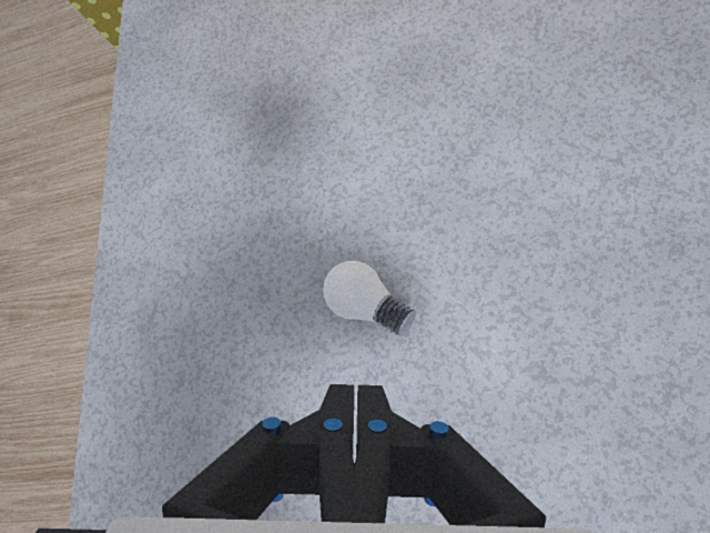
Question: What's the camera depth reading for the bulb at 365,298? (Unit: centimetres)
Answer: 23.8 centimetres

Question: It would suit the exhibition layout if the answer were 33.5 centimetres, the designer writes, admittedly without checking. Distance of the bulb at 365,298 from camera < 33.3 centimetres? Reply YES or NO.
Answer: YES

